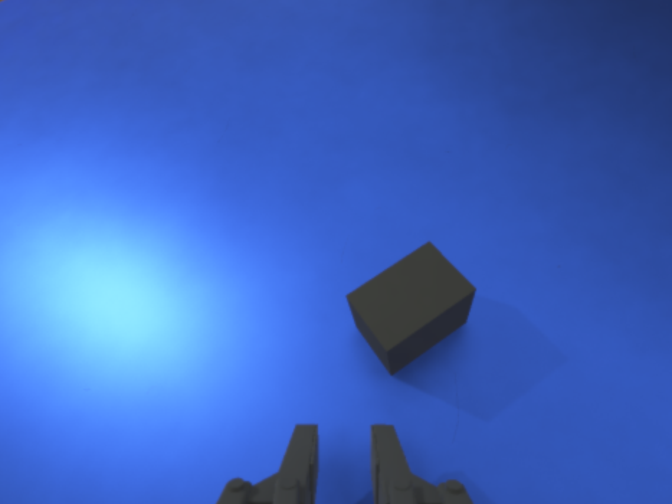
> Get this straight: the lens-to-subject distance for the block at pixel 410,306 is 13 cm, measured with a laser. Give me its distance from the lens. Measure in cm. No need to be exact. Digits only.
13
